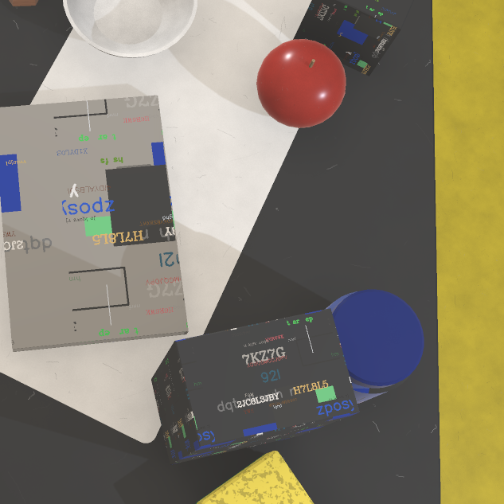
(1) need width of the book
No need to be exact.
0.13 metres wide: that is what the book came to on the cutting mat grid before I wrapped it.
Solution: 0.13 metres
